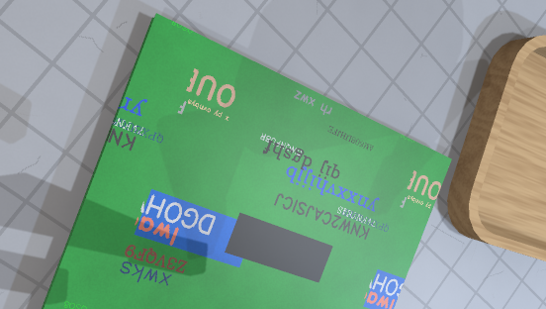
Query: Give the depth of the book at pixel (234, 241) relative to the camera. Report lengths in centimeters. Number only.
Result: 20.9
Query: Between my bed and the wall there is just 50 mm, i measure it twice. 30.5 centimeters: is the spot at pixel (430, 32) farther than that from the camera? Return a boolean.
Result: false
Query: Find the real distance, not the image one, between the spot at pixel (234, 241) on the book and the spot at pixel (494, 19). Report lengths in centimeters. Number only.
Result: 17.9
